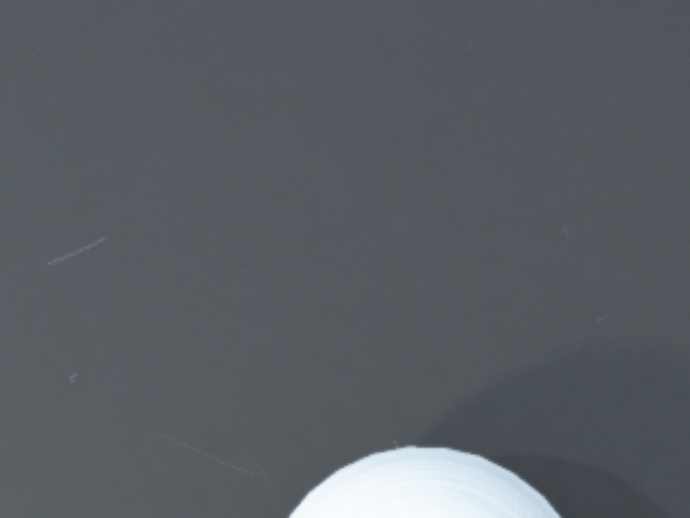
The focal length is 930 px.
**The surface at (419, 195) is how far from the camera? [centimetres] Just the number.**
24.8

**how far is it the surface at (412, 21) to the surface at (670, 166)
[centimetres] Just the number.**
8.1

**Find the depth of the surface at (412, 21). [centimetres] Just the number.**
26.5

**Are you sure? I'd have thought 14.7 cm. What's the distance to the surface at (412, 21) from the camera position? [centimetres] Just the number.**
26.5

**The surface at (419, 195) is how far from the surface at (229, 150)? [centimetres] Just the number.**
5.3

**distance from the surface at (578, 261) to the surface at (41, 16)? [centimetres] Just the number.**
16.7

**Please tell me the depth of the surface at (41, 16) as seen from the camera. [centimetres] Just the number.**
27.2

